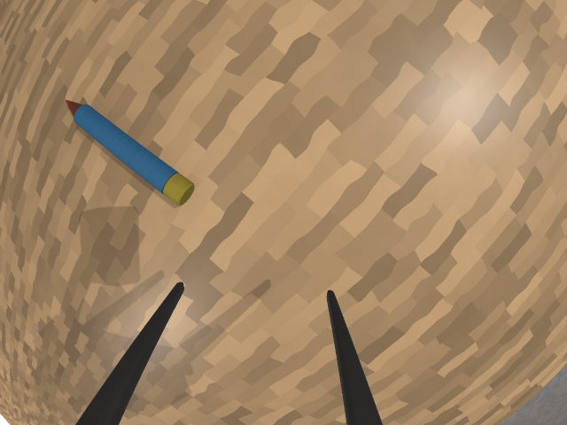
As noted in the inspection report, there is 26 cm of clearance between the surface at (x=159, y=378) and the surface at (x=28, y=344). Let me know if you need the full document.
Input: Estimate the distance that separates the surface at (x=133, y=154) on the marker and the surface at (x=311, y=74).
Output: around 12 cm
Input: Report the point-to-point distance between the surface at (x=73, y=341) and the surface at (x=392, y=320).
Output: around 33 cm
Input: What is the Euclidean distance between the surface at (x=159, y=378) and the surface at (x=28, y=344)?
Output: 26 cm
